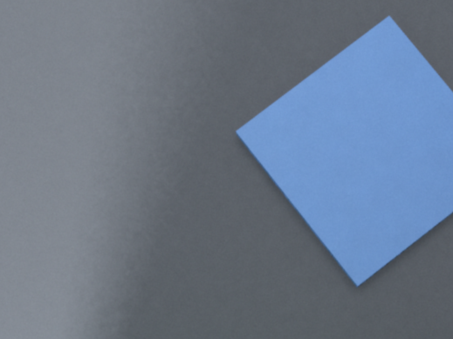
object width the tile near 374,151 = 2 inches
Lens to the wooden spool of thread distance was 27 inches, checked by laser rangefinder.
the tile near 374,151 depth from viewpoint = 14 inches
